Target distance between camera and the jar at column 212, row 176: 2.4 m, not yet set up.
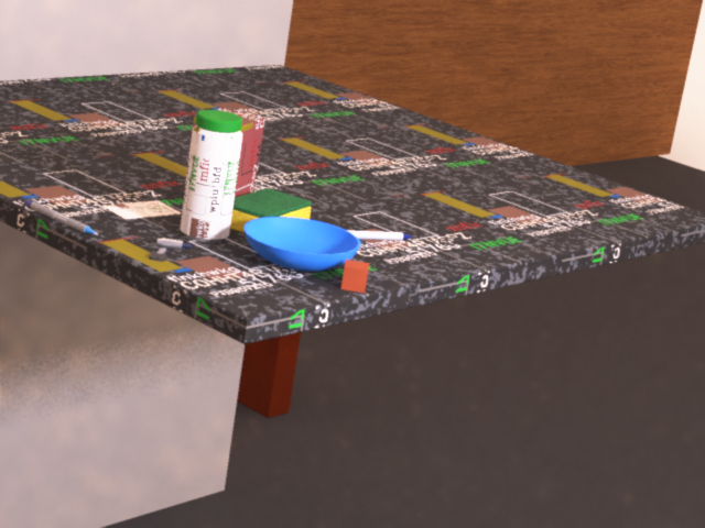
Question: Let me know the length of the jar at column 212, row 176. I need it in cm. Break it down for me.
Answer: Distance from the camera: about 205.1 cm
Edge pixels: (203, 241), (220, 110)
Span in pixels = sqrt((220 - 203)^2 + (241 - 110)^2) = 132 px
Focal length: about 1700 px
Real span = distance from the camera * span in pixels / focal length = 205.1 * 132 / 1700 = 15.9 cm
